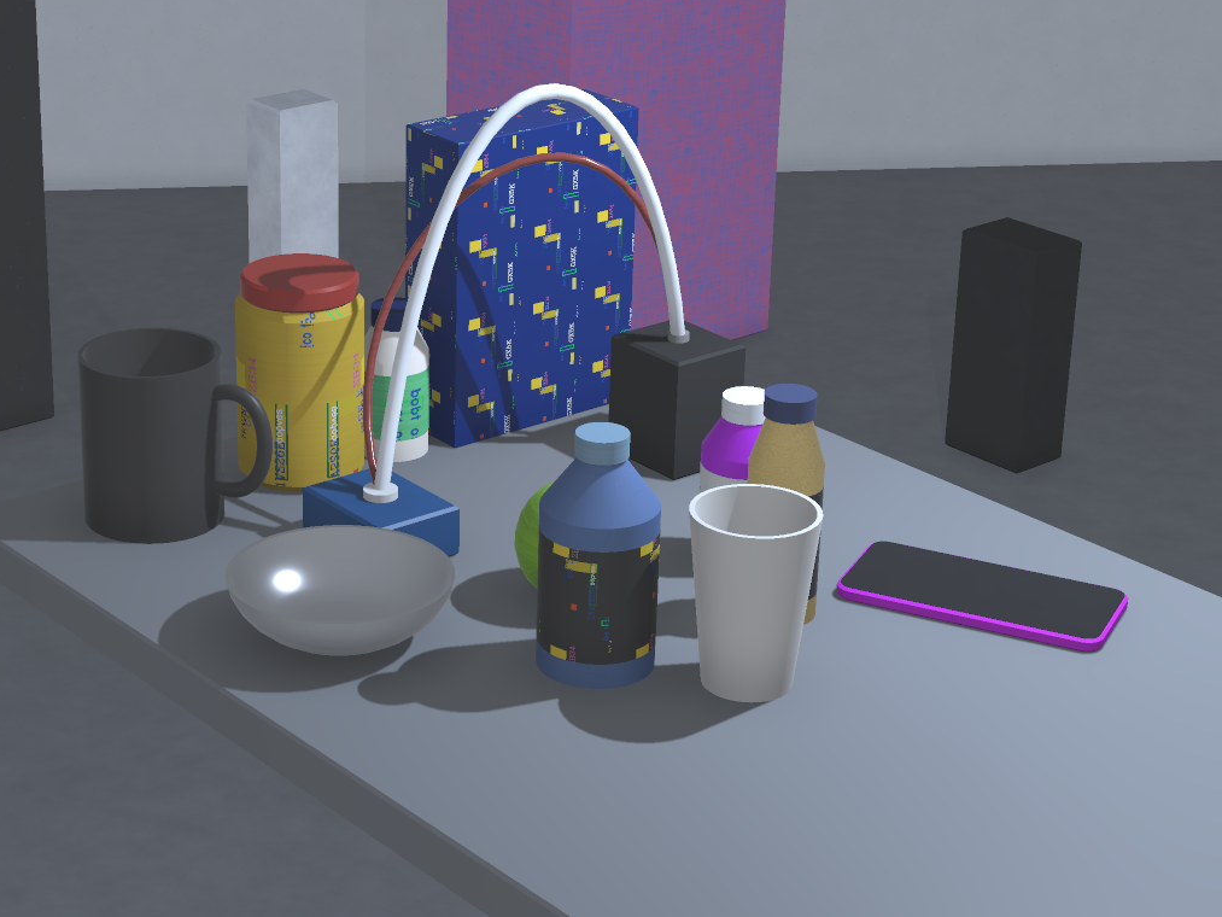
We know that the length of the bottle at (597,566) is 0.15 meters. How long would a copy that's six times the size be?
0.9 meters
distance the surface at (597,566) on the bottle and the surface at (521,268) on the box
0.38 meters
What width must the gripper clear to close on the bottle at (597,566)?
0.07 meters
